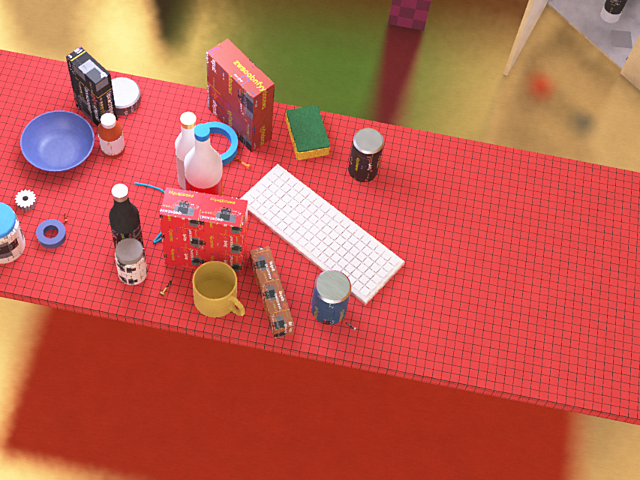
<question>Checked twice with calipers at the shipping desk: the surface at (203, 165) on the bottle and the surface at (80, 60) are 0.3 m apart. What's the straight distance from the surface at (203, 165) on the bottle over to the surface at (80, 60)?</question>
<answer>Straight line: 0.3 m.</answer>
